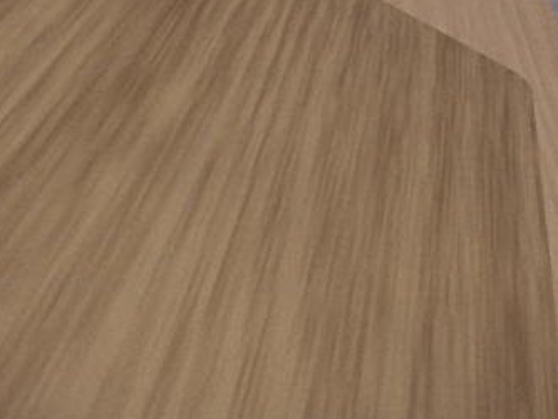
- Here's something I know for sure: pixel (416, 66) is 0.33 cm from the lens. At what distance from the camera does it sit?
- 0.33 cm can't be right. It looks like about 0.328m.
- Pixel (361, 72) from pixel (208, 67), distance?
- 0.076m
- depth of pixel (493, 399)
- 0.212m
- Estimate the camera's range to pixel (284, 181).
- 0.236m
